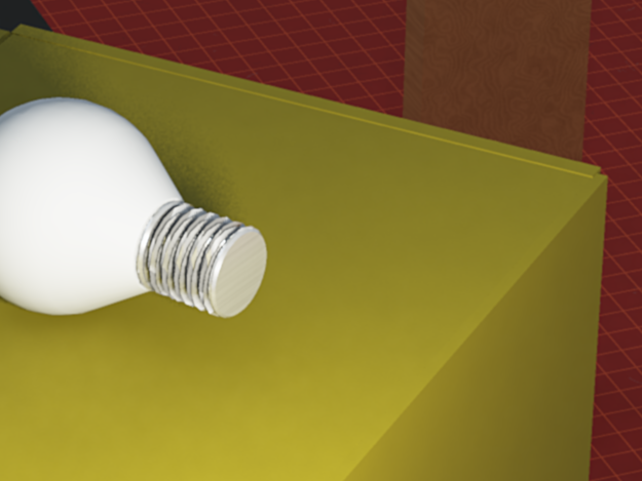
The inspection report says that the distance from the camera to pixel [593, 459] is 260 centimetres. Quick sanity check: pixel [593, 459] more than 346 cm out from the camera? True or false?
false

